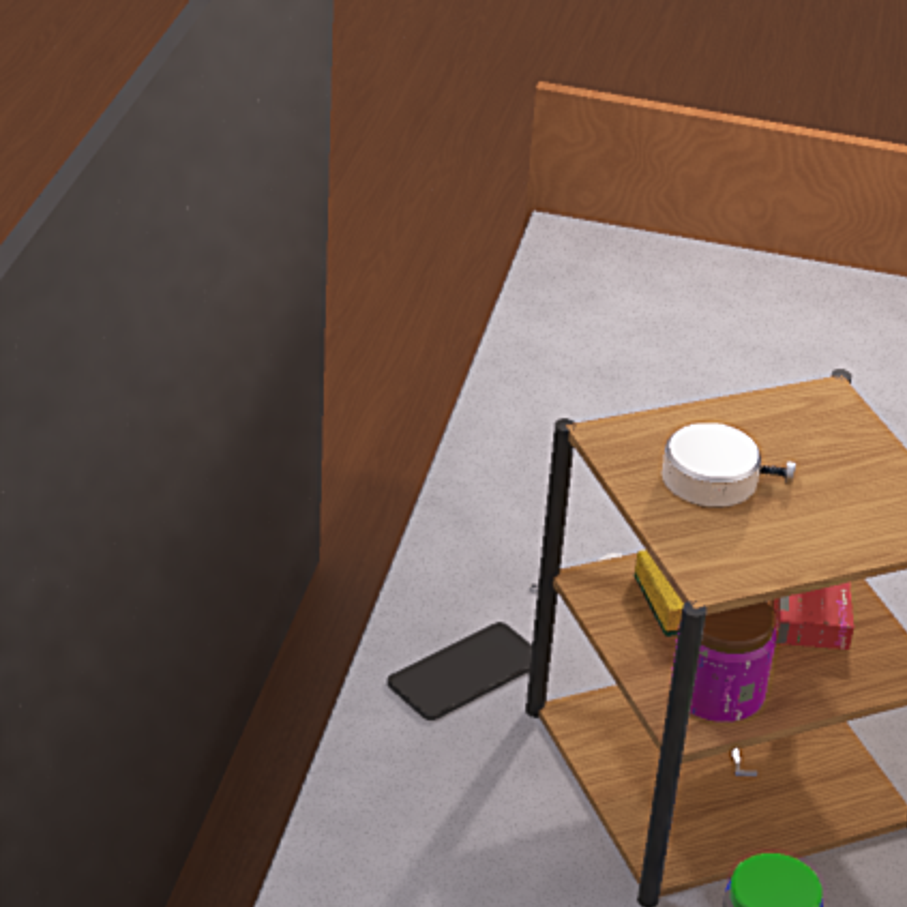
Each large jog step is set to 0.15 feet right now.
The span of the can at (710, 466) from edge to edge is 0.3 feet.
